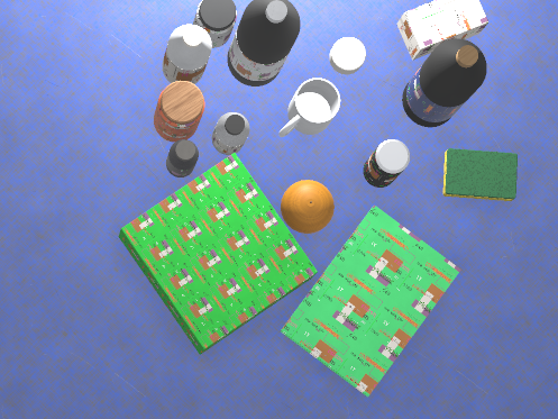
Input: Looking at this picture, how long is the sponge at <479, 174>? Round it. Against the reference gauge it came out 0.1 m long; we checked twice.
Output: 0.1 m
